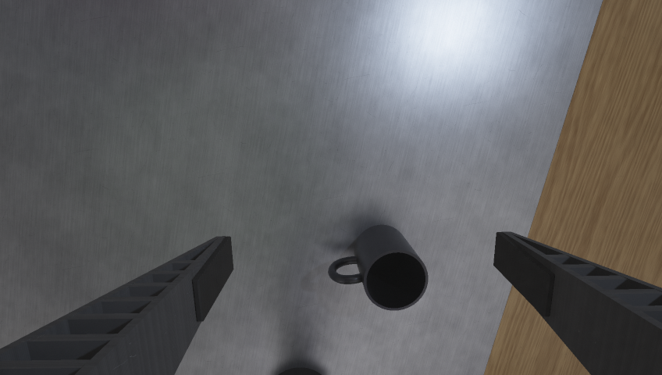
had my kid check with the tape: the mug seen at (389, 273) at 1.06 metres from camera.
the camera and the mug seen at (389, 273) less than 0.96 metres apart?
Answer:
nope
